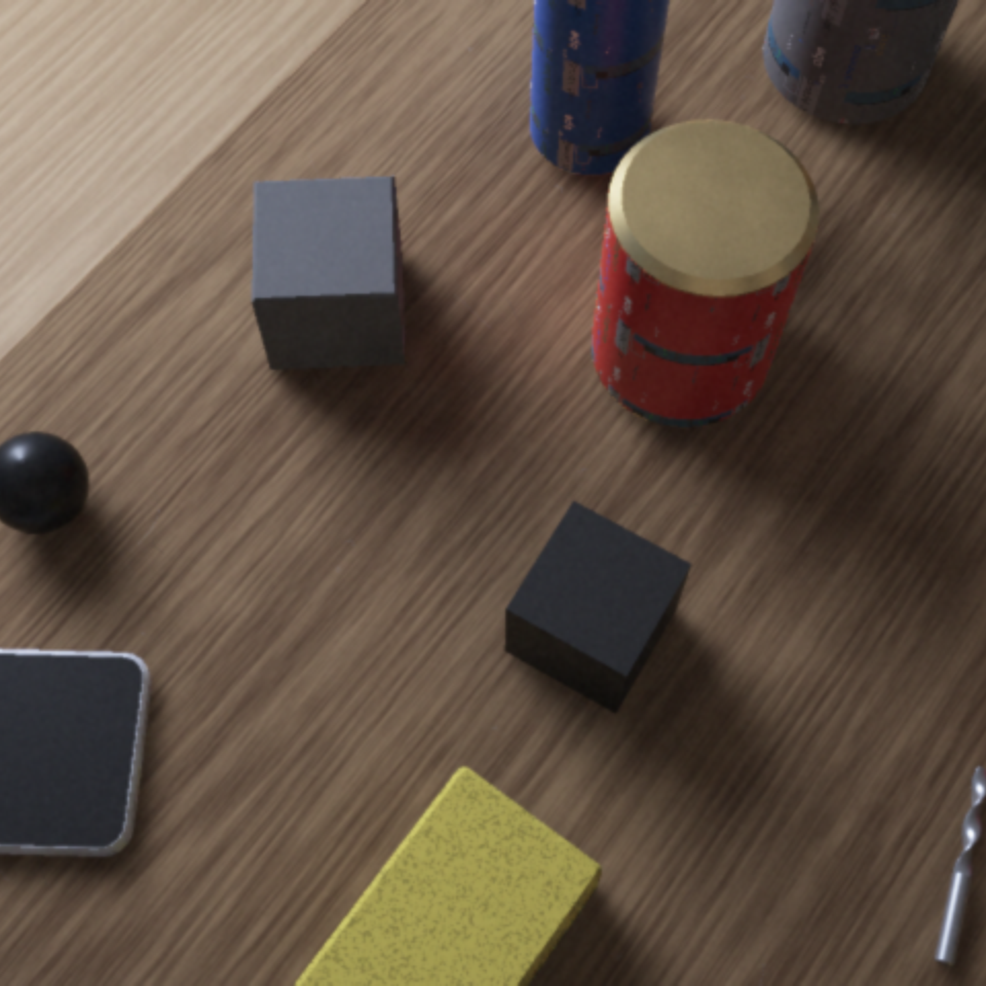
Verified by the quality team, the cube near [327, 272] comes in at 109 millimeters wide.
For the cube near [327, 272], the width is 109 millimeters.
